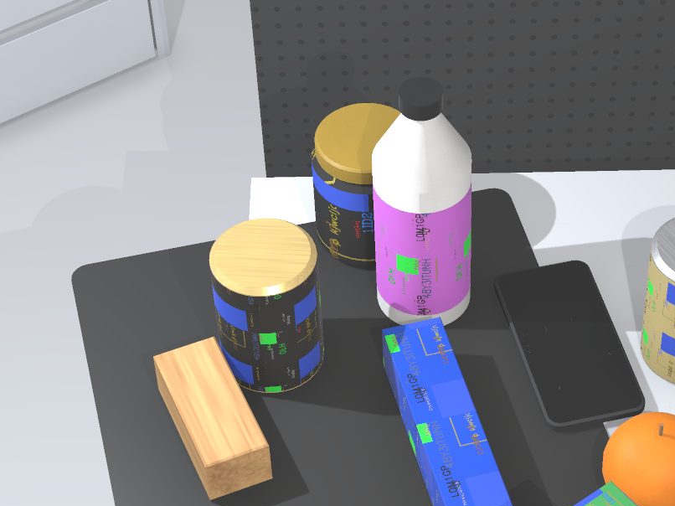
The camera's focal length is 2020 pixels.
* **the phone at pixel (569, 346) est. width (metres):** 0.07
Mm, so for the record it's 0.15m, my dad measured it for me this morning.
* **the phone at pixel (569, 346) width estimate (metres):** 0.15
